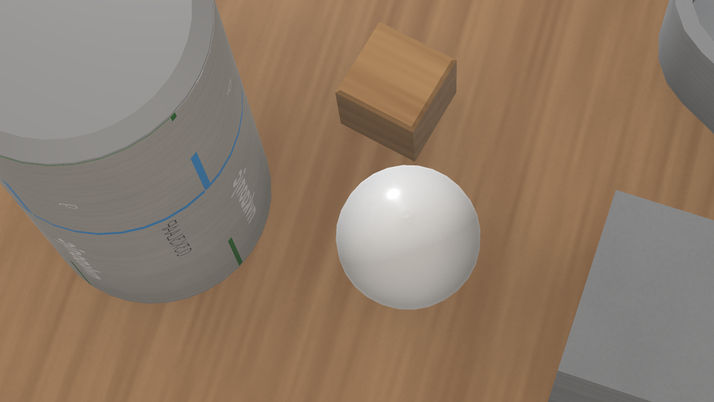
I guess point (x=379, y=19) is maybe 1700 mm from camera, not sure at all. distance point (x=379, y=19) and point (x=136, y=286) approximately 114 mm
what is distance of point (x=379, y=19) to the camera approximately 458 mm
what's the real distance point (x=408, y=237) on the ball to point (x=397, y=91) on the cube approximately 50 mm
